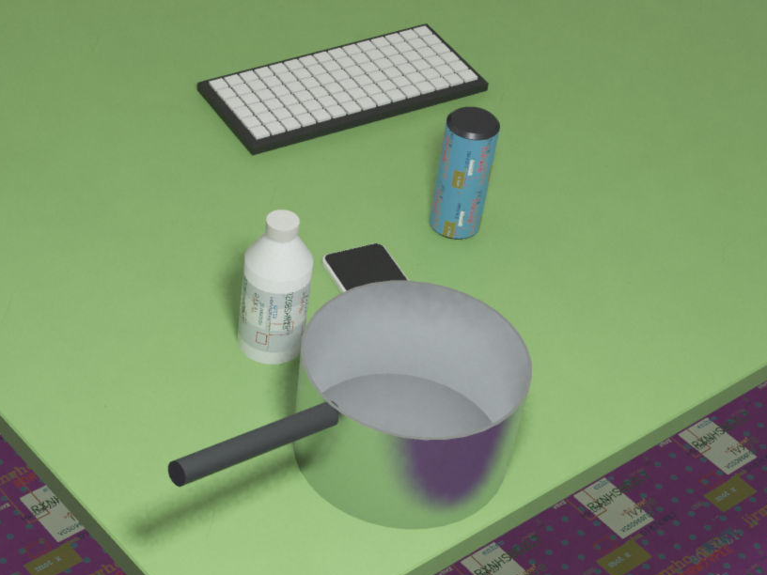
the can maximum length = 0.14 meters
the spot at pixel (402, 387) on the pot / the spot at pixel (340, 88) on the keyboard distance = 0.46 meters
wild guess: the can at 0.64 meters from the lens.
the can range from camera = 1.84 meters
